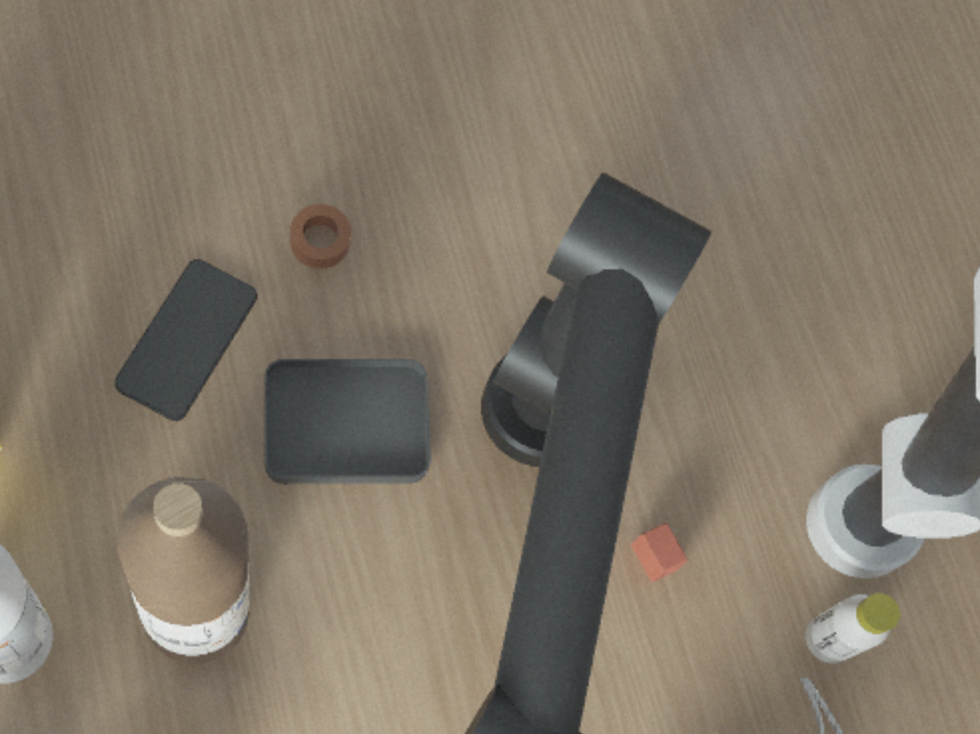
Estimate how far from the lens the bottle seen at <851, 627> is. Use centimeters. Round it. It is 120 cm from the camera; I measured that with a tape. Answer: 120 cm
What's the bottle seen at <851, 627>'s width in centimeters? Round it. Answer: 4 cm
